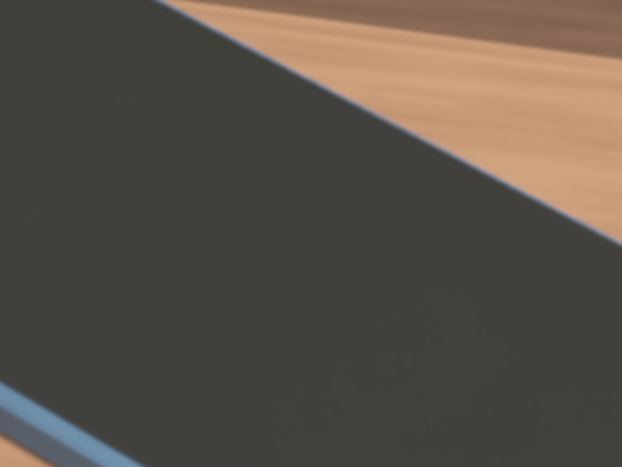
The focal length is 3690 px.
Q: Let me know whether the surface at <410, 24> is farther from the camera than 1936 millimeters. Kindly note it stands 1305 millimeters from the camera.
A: no
